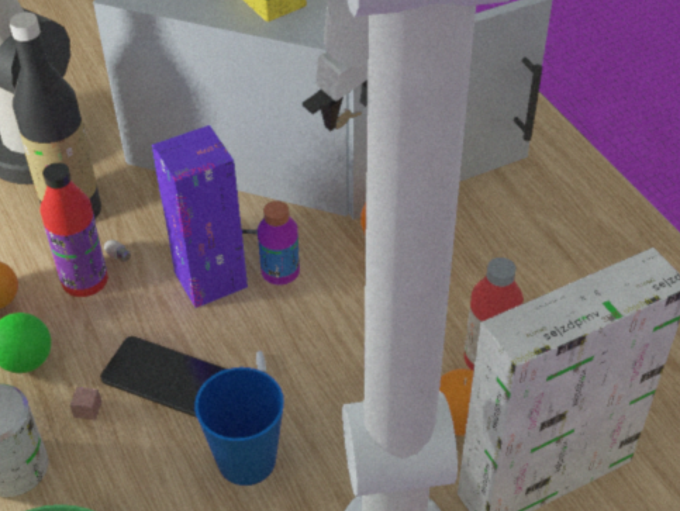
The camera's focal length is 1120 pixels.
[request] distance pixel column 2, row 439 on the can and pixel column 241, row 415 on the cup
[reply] ~25 cm
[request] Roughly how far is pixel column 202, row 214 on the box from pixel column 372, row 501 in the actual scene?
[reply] ~39 cm
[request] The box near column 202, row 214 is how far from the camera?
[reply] ~126 cm
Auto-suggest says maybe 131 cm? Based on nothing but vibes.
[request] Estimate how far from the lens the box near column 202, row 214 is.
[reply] ~126 cm
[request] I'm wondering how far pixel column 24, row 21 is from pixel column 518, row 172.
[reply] ~67 cm
